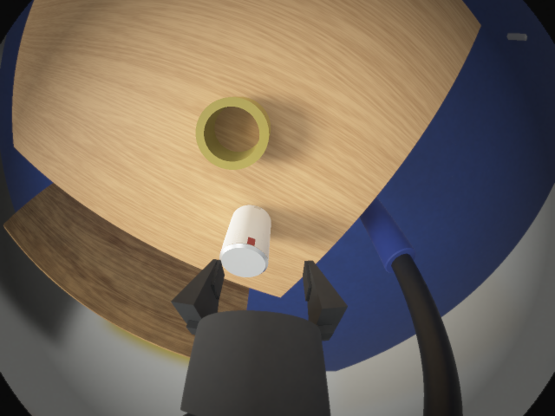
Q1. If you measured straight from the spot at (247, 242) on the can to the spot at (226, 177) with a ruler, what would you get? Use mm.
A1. 124 millimetres

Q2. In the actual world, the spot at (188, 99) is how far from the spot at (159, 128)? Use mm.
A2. 74 millimetres

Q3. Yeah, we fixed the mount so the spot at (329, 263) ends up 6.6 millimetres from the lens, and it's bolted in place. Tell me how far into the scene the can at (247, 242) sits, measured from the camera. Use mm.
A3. 273 millimetres

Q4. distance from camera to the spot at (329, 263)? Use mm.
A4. About 1632 millimetres, going by the photo. Is 6.6 millimetres a typo?

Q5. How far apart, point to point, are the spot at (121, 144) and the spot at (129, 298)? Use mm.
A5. 542 millimetres

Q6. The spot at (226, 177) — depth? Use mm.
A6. 331 millimetres

